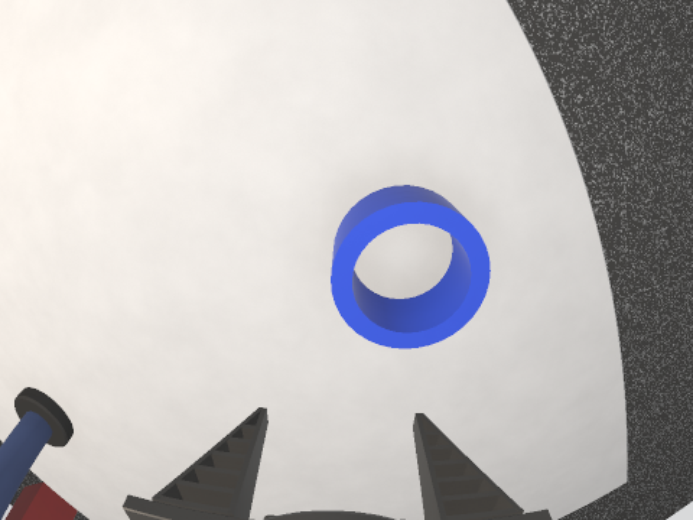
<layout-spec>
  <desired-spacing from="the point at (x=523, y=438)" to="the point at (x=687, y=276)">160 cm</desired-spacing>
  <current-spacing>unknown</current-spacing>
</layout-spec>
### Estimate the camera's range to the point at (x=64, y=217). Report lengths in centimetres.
Relative to the camera, the point at (x=64, y=217) sits at a depth of 26.9 cm.

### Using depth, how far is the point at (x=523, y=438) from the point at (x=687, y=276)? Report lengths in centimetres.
In the real scene, the point at (x=523, y=438) and the point at (x=687, y=276) are separated by 162.7 cm, point to point.

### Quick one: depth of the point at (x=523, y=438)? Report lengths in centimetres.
Seen from the camera, the point at (x=523, y=438) lies at a depth of 36.7 cm.

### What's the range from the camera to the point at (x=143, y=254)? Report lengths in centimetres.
The camera sees the point at (x=143, y=254) at a depth of 28.2 cm.

